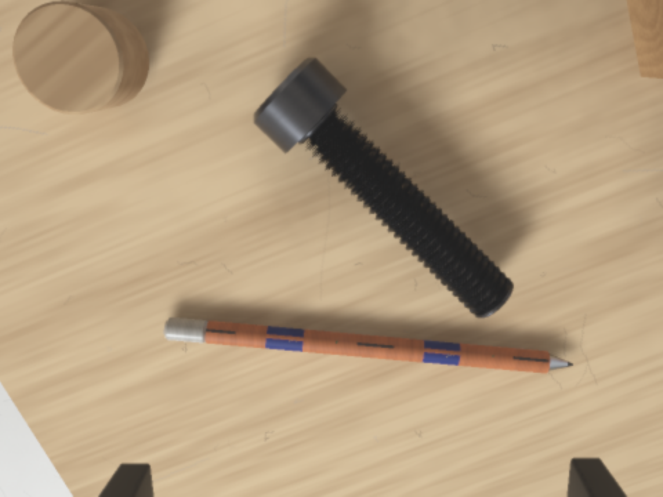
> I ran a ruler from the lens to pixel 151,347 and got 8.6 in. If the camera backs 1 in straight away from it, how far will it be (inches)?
9.6 in
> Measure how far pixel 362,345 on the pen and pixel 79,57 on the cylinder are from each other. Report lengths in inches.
about 4.5 in
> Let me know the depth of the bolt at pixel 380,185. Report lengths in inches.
about 7.1 in
